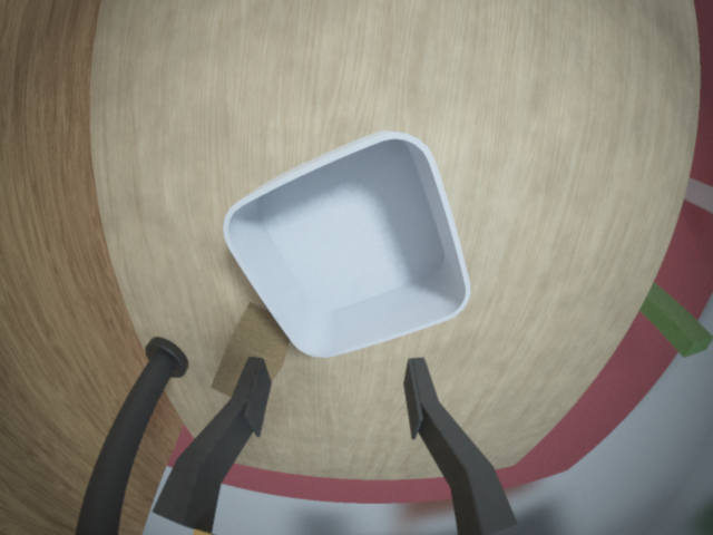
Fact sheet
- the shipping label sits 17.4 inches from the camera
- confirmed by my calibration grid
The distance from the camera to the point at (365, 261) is 13.1 inches.
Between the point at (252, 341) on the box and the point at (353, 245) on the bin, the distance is 6.5 inches.
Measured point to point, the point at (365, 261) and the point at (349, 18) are 10.7 inches apart.
